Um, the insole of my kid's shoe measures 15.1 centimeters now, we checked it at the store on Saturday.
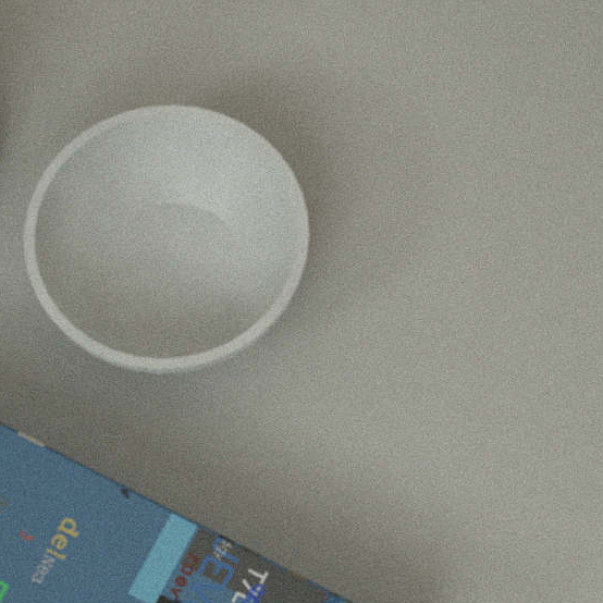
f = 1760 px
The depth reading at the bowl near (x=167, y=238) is 52.8 centimeters.
